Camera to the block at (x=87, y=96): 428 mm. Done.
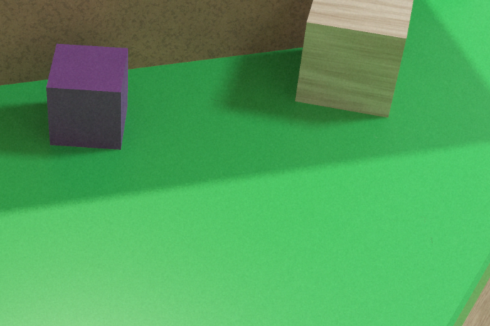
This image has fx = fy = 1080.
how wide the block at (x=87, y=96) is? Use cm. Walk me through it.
Depth ≈ 42.8 cm (from the question)
Endpoints: (46, 94), (127, 99)
Size in the image = √((127 - 46)² + (99 - 94)²) = 81 px
Physical size = depth · size in the image / focal length = 42.8 · 81 / 1080 = 3.2 cm
